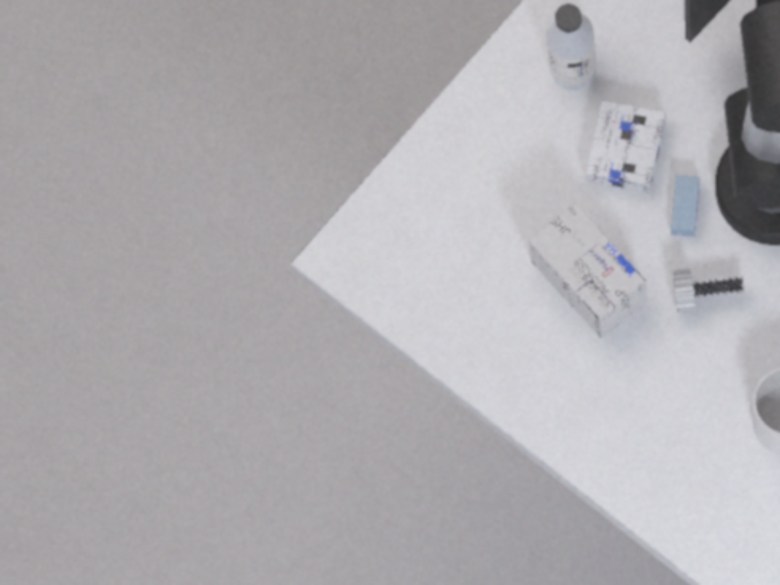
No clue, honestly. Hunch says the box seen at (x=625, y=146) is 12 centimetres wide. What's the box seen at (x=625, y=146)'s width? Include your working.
Depth ≈ 492.3 cm
Edge pixels: (594, 140), (656, 153)
Size in pixels = √((656 - 594)² + (153 - 140)²) = 63 px
Focal length ≈ 4400 px
Actual size = depth · size in pixels / focal length = 492.3 · 63 / 4400 = 7.0 cm
